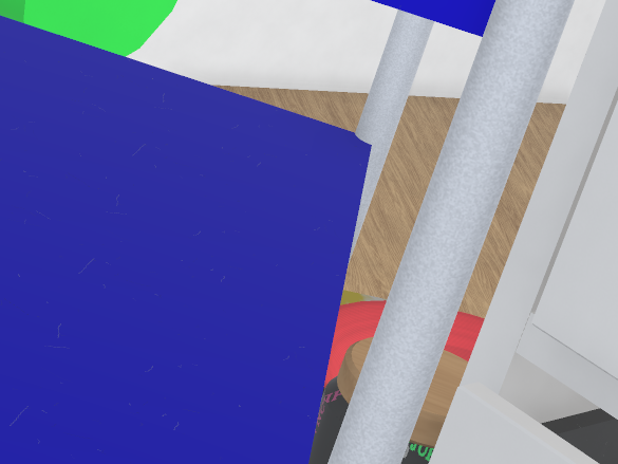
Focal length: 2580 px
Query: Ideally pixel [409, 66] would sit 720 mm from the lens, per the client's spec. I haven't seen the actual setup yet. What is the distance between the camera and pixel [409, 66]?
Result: 947 mm
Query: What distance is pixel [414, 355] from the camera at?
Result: 515 mm
